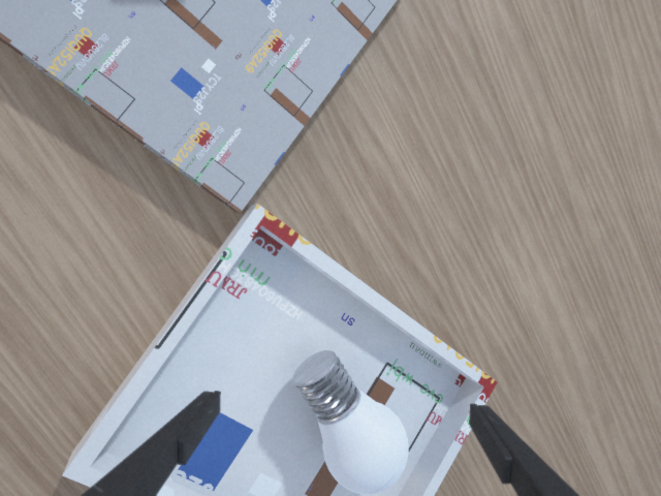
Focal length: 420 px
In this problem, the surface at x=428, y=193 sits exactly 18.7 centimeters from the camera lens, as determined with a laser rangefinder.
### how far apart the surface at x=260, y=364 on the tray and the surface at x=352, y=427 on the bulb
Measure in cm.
4.2 centimeters.

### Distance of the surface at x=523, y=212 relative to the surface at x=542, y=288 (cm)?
4.2 centimeters.

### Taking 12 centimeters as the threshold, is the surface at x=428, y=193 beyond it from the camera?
Yes.

